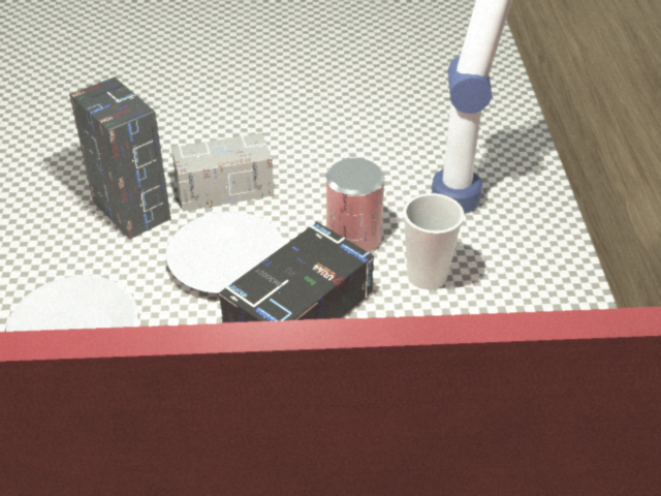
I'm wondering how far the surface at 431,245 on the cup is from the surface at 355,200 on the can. about 4.4 inches
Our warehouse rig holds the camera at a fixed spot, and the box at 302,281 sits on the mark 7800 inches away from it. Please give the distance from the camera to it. That 7800 inches doesn't fit this picture. I'd estimate 42.6 inches.
